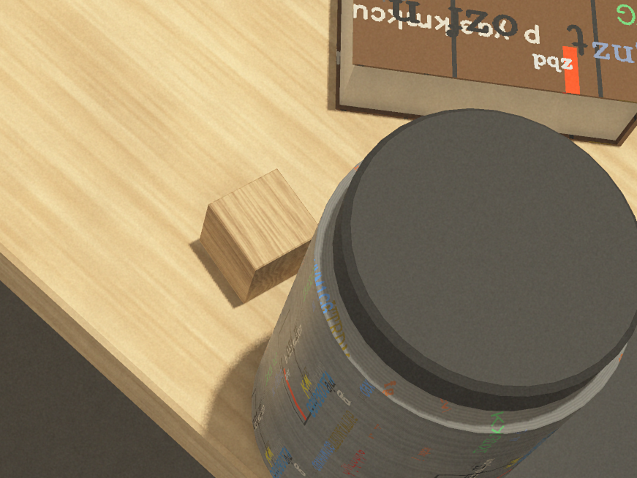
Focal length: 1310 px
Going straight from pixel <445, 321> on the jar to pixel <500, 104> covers 0.204 metres.
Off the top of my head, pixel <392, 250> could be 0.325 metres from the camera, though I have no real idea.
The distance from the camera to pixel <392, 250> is 0.329 metres.
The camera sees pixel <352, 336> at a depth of 0.335 metres.
